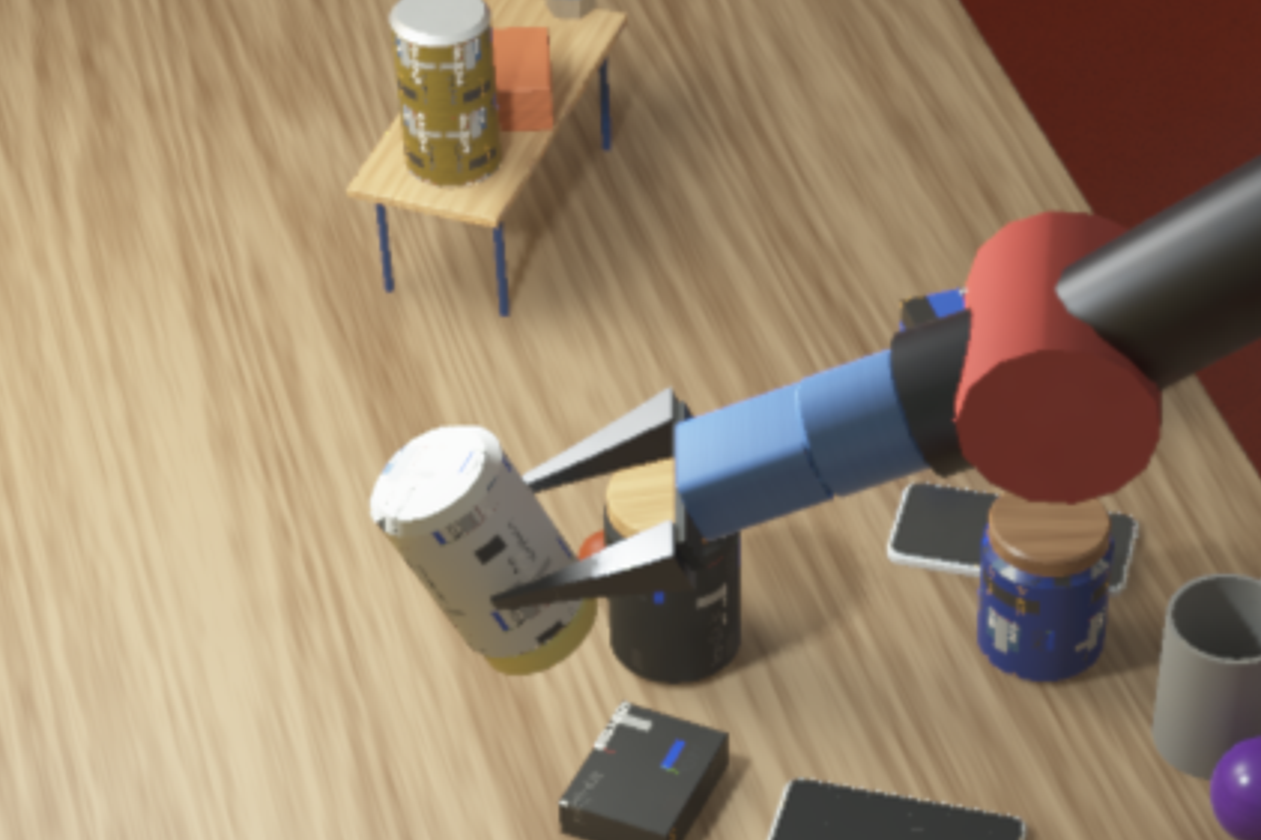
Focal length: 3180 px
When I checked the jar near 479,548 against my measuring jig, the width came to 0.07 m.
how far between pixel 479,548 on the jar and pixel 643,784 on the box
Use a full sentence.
Measured in 3D, the distance from pixel 479,548 on the jar to pixel 643,784 on the box is 0.45 m.
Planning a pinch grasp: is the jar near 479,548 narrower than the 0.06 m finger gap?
nope
